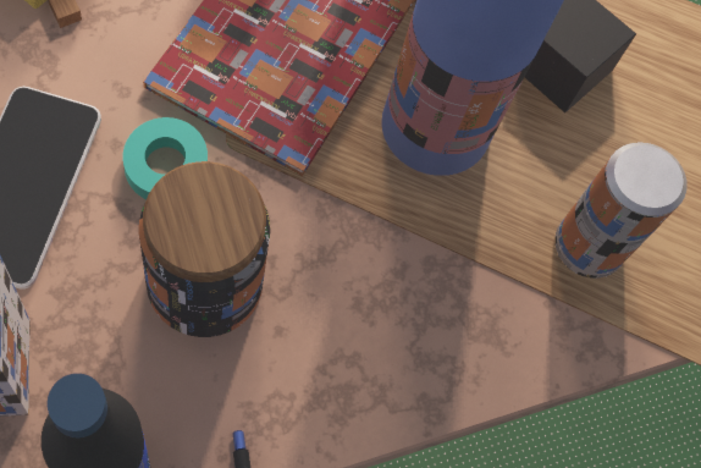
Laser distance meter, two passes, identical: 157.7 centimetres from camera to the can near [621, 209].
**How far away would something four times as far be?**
630.8 centimetres

